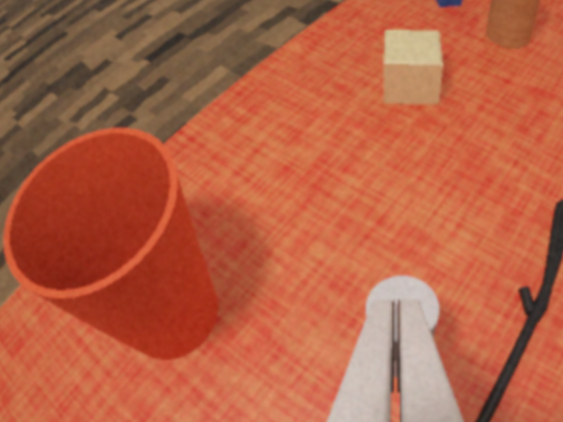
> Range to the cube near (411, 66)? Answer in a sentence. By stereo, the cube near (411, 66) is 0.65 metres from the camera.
The camera sees the cube near (411, 66) at a depth of 0.65 metres.
